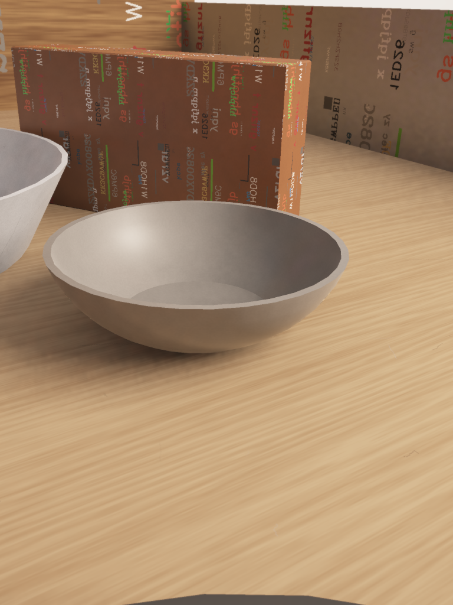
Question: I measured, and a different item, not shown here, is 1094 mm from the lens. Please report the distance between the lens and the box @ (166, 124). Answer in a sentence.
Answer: The box @ (166, 124) sits about 351 mm away.

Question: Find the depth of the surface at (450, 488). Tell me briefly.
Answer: Estimated at 177 mm.

